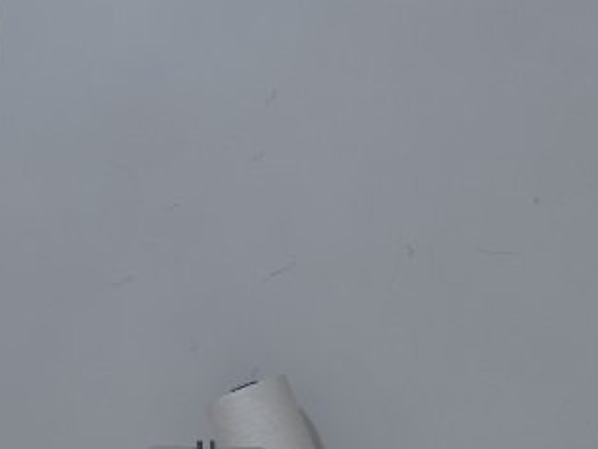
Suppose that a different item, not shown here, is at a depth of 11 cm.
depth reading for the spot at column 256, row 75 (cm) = 29
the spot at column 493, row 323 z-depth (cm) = 27
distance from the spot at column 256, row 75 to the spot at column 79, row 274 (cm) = 9
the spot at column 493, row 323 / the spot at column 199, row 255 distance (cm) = 9
